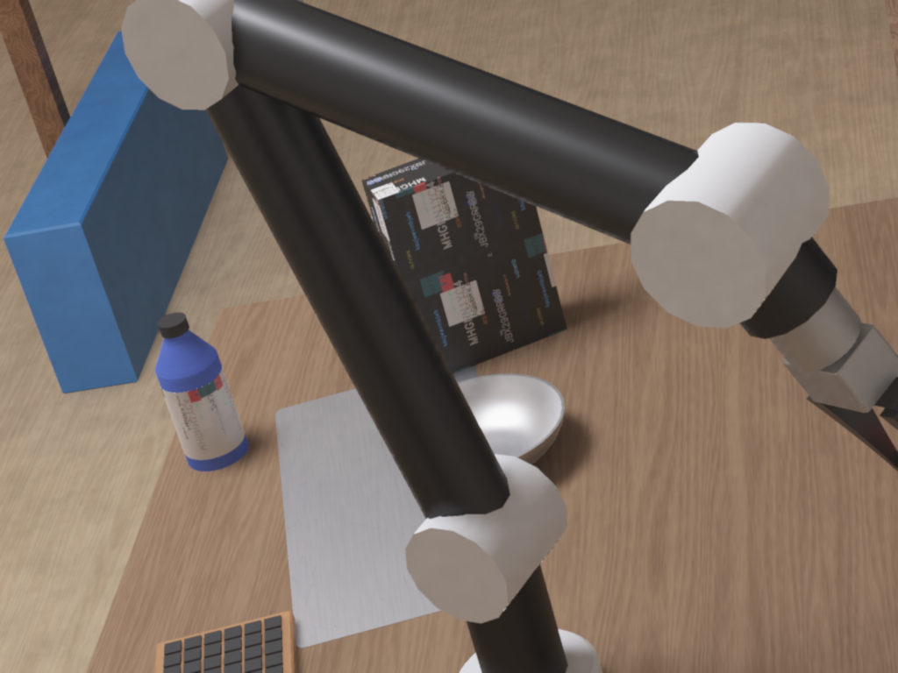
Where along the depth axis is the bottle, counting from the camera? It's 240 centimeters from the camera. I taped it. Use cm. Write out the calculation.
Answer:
Distance: about 240.0 cm (your figure)
There's nothing to calculate: the depth is 240.0 cm.
